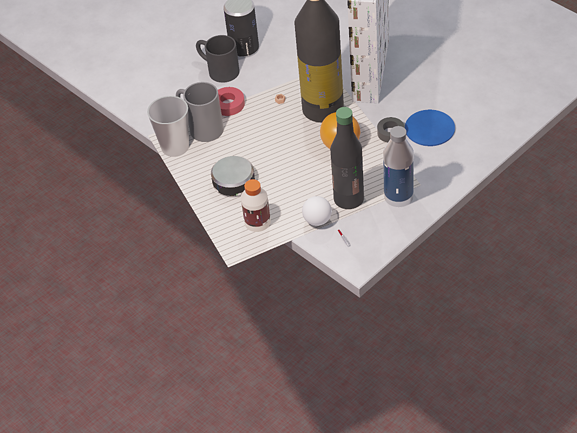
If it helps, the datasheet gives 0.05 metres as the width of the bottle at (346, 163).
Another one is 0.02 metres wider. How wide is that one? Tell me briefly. It works out to 0.07 metres.
